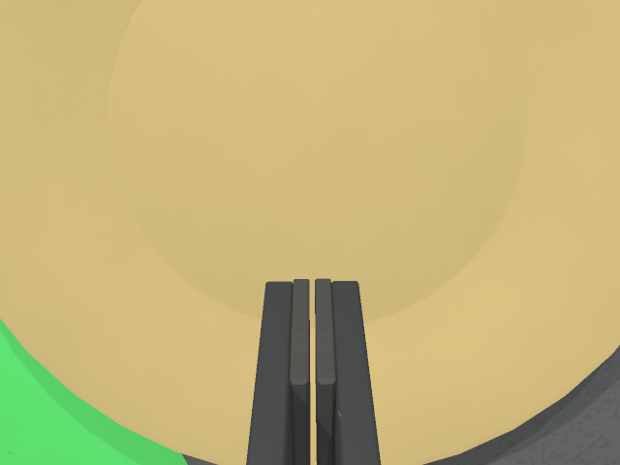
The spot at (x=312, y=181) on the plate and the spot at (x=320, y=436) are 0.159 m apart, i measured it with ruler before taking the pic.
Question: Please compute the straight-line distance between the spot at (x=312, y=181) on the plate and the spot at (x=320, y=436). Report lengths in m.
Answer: 0.159 m

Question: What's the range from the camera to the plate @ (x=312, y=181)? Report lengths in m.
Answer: 0.235 m

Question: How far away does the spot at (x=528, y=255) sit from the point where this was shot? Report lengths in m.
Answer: 0.237 m

